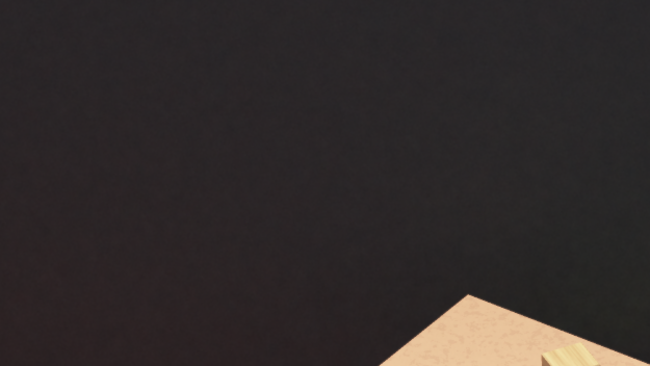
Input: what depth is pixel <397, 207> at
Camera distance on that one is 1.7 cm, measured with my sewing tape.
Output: About 1.71 meters, going by the photo. Is 1.7 cm a typo?
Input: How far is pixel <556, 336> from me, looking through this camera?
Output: 1.65 meters
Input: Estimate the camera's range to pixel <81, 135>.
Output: 1.7 meters
